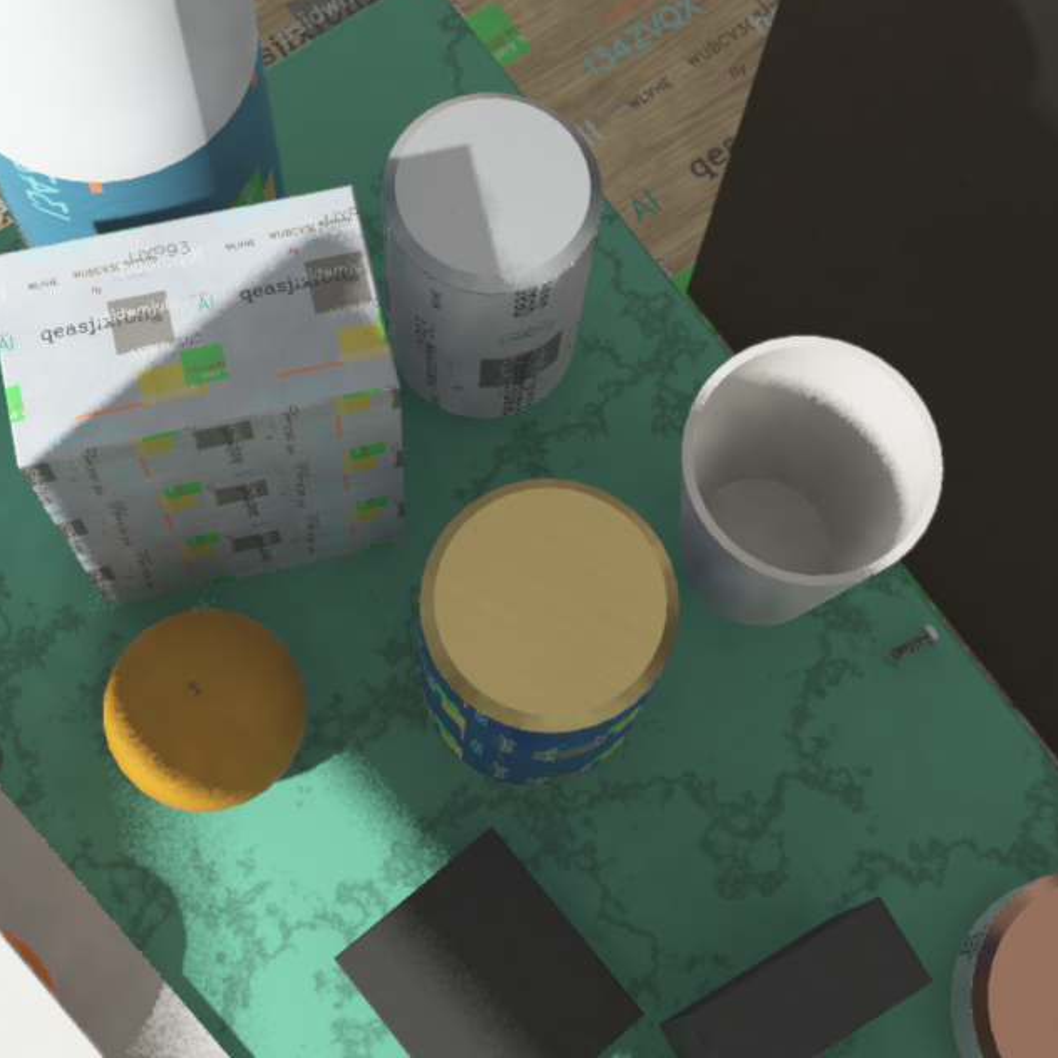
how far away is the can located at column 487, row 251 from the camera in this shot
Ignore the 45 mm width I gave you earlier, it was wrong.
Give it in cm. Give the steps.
True size ~ 6.2 cm
Edges: (385, 255), (591, 255)
Apparent size = 591 - 385 = 206 px
Focal length ~ 1990 px
Depth = focal length * true size / apparent size = 1990 * 6.2 / 206 = 59.9 cm
